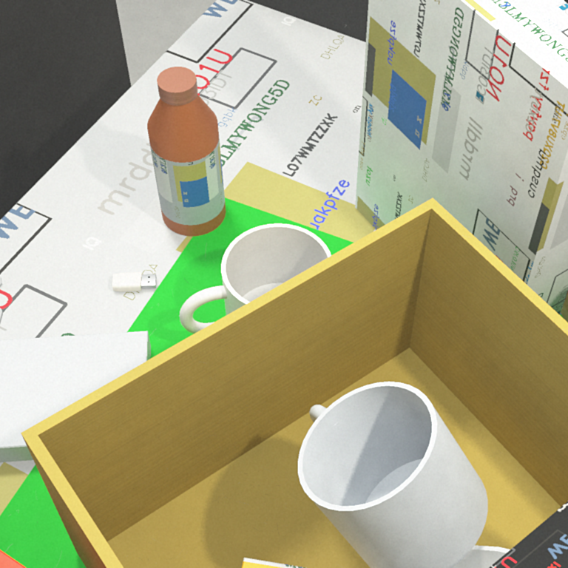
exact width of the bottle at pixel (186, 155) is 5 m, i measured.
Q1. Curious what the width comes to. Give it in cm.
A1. About 5 centimeters, going by the photo. Is 5 m a typo?

